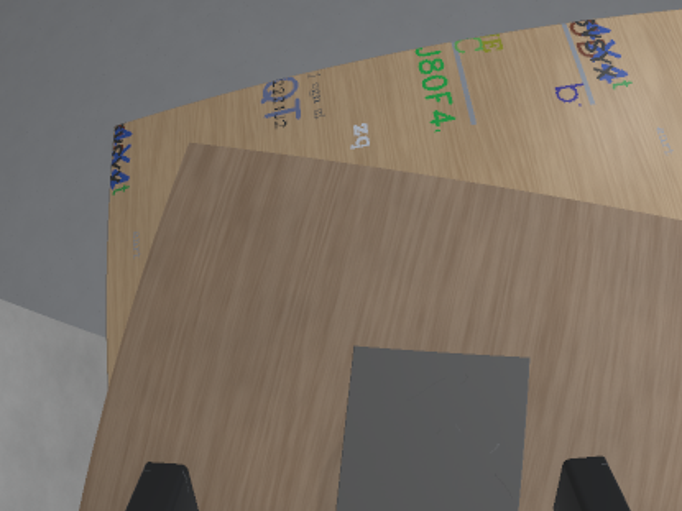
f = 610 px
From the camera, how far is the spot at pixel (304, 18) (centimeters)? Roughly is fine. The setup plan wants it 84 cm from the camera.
119 cm
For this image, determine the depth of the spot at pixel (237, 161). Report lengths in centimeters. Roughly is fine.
32 cm
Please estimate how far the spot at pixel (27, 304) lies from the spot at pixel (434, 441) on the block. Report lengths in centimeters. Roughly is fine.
117 cm
